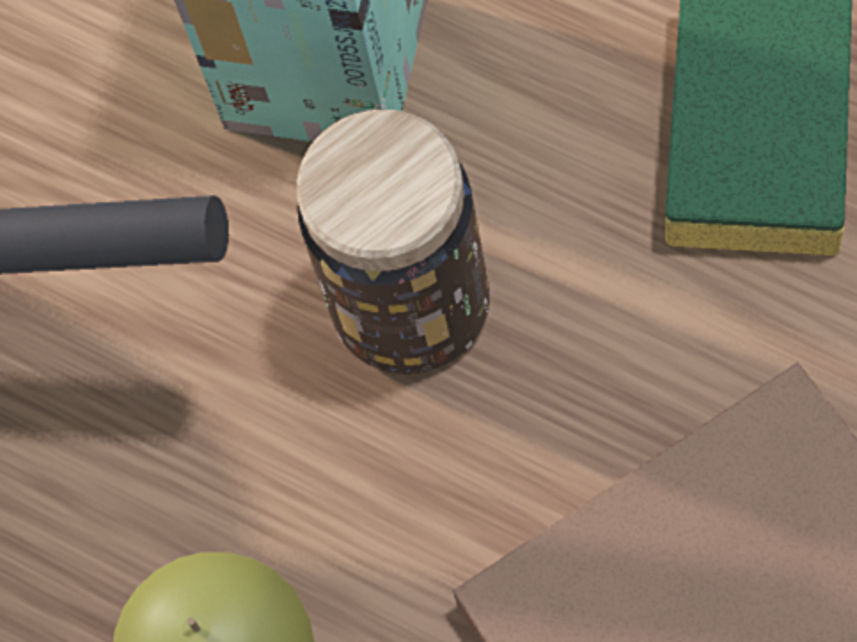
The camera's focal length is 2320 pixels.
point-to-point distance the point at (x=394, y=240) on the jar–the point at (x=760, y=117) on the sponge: 18 cm
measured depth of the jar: 78 cm
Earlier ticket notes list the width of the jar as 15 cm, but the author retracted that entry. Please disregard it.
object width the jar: 6 cm
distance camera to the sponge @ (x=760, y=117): 89 cm
